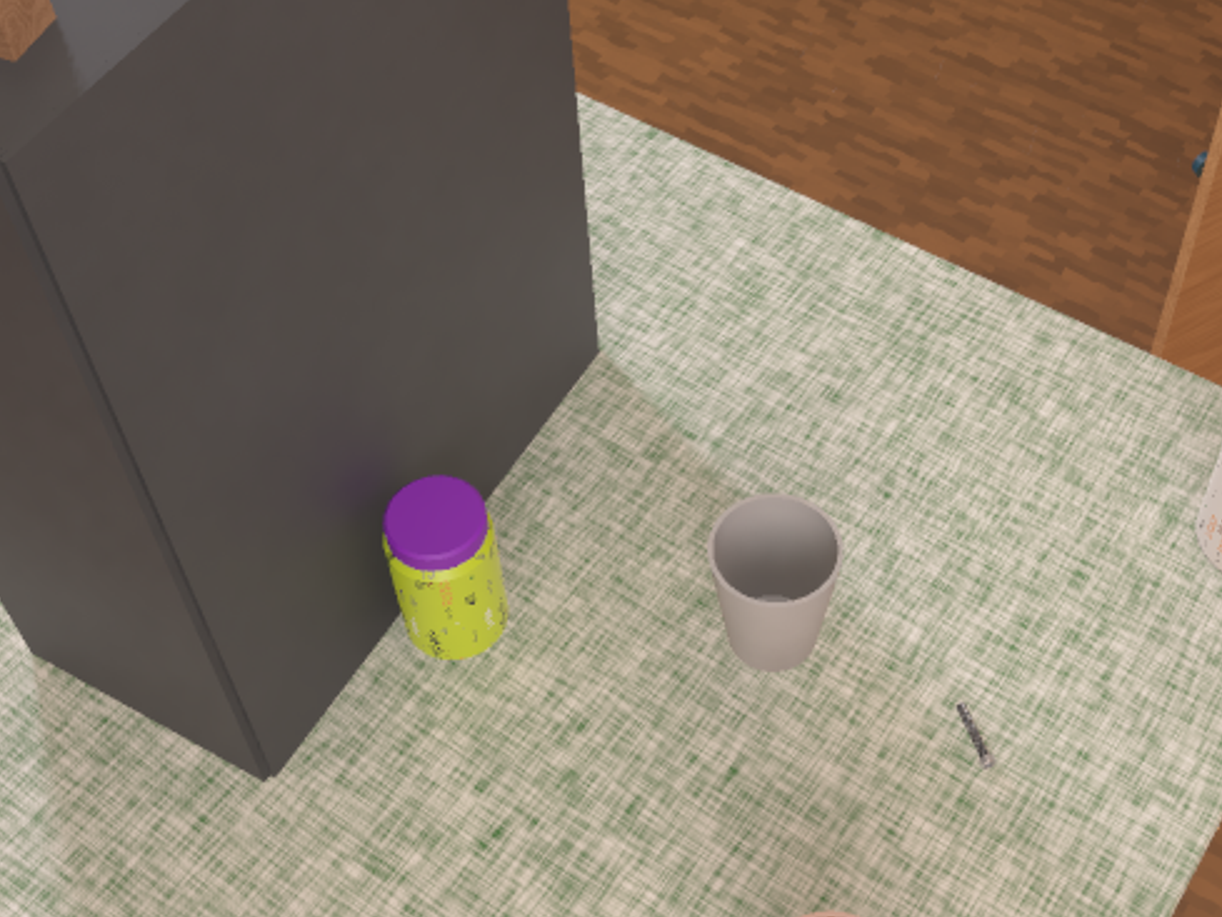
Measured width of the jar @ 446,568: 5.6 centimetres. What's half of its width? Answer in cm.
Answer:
Going by the figure you gave, it's 2.8 centimetres.
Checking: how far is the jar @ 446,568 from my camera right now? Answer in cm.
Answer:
Depth: 92.2 centimetres.
